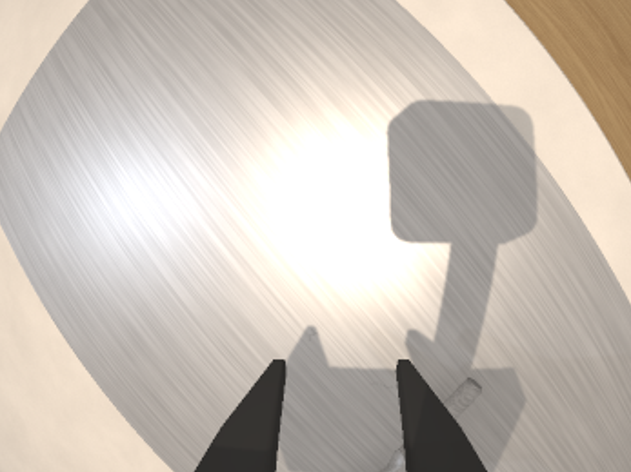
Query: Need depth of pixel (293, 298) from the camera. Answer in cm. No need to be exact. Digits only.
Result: 16
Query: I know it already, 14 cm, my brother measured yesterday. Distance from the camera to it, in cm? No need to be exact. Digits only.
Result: 14
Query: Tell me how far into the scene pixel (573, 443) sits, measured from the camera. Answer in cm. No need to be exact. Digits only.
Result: 12
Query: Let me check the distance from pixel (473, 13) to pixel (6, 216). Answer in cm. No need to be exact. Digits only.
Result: 25
